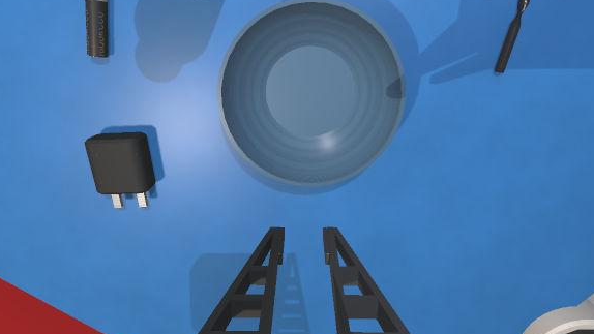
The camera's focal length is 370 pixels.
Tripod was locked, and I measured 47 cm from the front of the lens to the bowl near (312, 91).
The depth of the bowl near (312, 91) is 47 cm.
